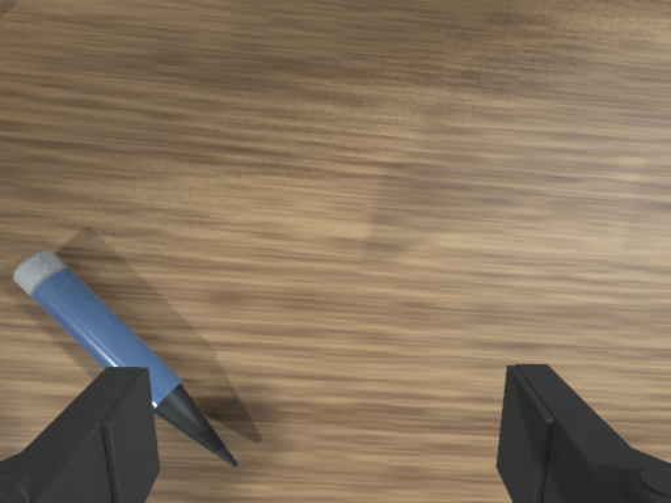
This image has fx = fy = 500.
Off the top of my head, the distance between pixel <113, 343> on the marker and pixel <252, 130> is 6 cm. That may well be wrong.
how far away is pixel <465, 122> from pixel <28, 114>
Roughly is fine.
14 cm.

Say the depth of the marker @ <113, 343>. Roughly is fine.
14 cm.

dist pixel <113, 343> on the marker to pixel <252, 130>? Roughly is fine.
8 cm.

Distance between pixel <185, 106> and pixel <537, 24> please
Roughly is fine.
12 cm.

